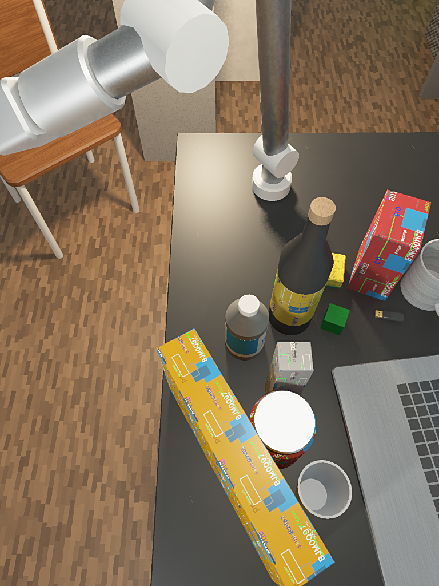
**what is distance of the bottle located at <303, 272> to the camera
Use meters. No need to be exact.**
0.61 m

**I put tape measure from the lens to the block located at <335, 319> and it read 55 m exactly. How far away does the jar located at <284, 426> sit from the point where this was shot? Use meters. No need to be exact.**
0.58 m

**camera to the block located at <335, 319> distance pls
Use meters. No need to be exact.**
About 0.76 m, going by the photo. Is 55 m a typo?

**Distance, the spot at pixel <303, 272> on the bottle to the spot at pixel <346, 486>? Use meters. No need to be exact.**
0.29 m

